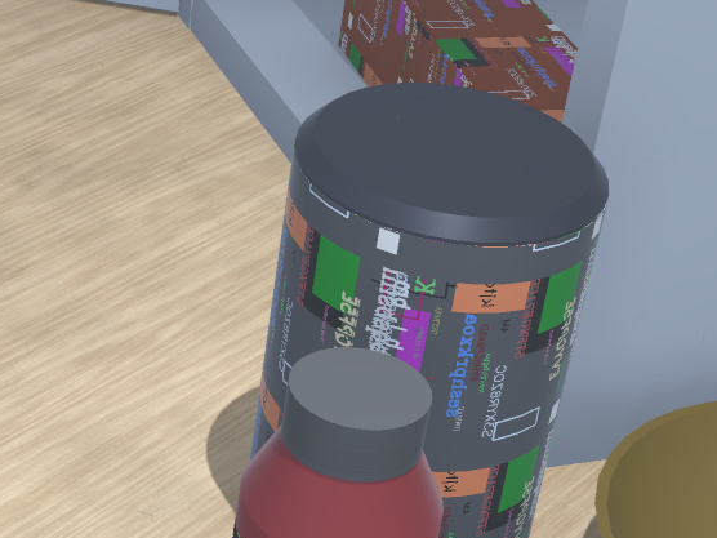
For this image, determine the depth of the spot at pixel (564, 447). Depth: 57.2 cm.
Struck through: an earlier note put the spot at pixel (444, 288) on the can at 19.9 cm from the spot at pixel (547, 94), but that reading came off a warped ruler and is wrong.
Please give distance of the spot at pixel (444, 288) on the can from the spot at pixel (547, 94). Around 19.1 cm.
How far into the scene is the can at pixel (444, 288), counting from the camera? Roughly 46.4 cm.
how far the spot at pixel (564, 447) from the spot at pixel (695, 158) Close to 9 cm.
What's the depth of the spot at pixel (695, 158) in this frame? Its depth is about 53.5 cm.
